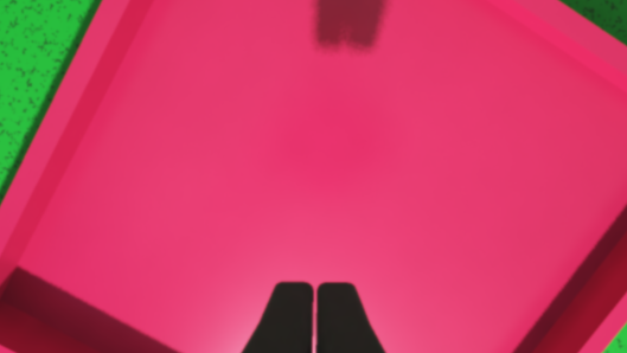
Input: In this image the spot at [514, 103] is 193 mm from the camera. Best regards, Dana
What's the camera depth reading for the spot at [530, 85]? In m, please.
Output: The depth is 0.191 meters.
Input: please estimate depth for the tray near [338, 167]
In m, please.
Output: 0.201 meters.
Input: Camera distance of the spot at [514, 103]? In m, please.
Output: The answer is 0.193 meters.
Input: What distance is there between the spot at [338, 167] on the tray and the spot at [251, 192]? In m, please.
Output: 0.034 meters
